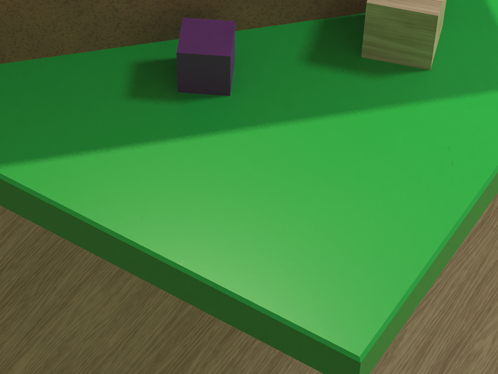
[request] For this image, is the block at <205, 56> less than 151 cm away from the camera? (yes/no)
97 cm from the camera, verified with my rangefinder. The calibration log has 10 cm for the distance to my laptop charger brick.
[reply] yes
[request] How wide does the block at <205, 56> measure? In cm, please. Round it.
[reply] 4 cm
